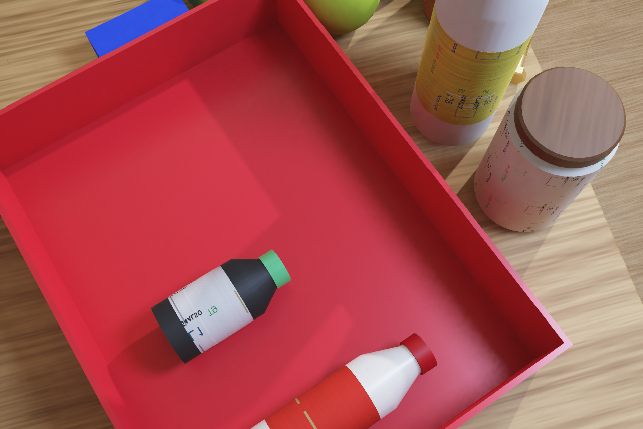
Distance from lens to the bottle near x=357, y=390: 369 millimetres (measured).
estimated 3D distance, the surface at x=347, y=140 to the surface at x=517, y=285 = 149 millimetres
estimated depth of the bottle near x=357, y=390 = 369 millimetres
